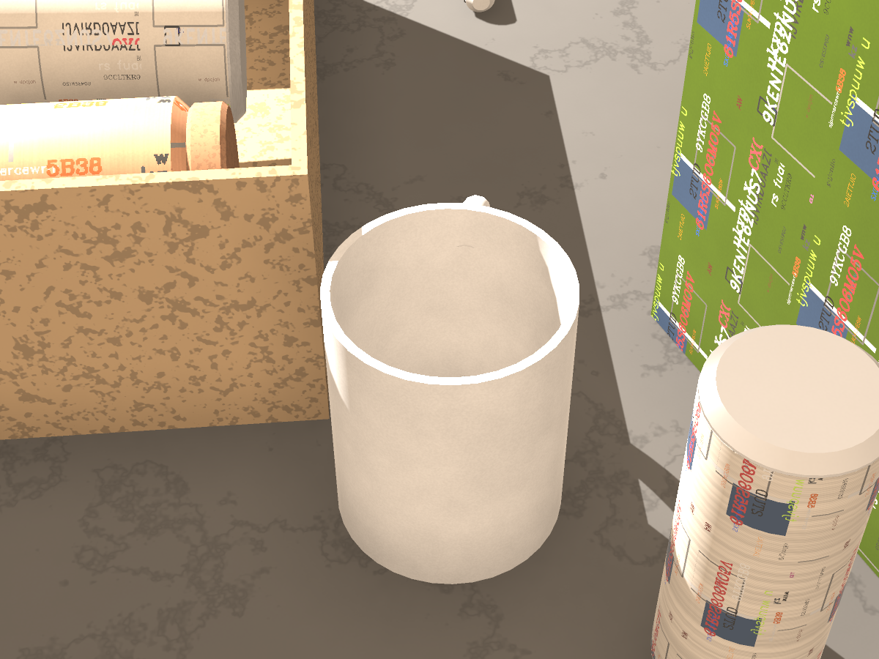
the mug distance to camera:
44.6 centimetres.
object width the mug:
7.7 centimetres.
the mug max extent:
12.9 centimetres.
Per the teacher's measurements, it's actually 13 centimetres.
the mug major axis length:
13 centimetres.
